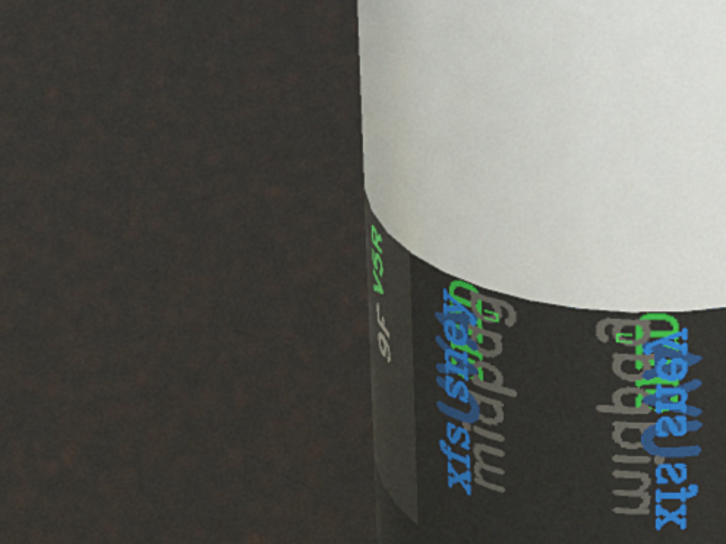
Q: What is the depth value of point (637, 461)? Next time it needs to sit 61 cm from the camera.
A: 54 cm
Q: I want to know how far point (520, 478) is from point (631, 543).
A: 1.9 cm
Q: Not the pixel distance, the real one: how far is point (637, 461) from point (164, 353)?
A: 54.3 cm
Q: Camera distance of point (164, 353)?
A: 107.4 cm
